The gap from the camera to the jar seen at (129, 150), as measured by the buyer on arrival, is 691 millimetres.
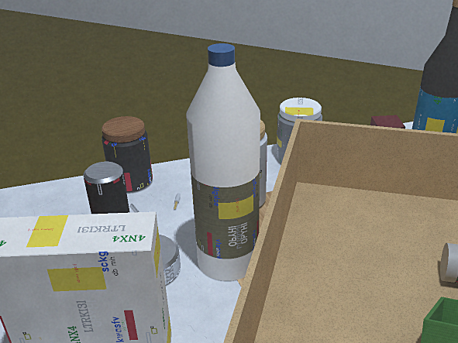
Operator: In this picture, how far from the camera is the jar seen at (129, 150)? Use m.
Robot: 0.691
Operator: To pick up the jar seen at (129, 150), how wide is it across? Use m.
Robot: 0.057
